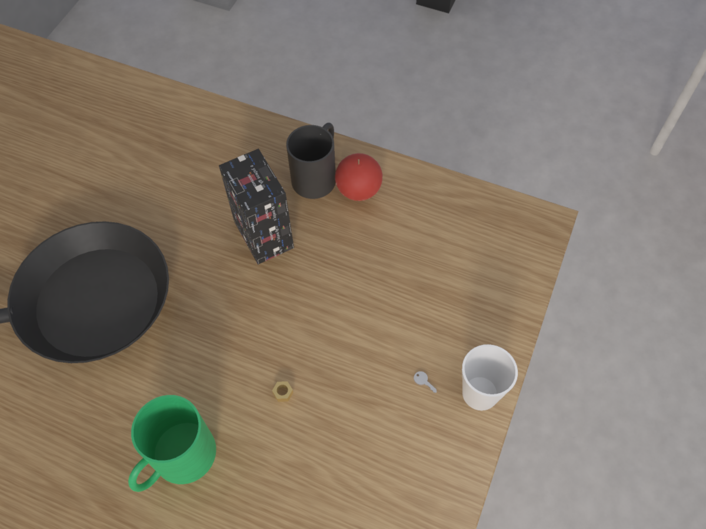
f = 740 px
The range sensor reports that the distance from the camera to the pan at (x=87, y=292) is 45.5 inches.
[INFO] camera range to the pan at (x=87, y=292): 45.5 inches.
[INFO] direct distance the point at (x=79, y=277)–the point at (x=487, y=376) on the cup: 25.6 inches.
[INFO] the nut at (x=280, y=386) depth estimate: 42.3 inches.
